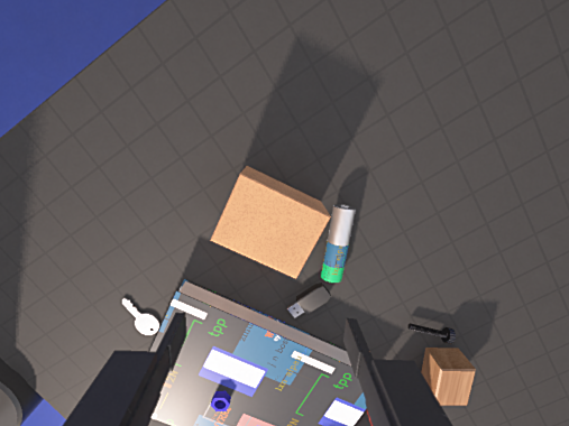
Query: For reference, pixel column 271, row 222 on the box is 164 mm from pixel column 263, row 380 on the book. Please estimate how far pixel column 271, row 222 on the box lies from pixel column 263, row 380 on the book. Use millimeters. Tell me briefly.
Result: 164 mm
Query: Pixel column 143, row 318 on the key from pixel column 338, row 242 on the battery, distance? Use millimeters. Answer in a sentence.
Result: It comes to 198 mm.
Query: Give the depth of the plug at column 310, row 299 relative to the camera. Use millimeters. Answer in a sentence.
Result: The camera is 285 mm from the plug at column 310, row 299.
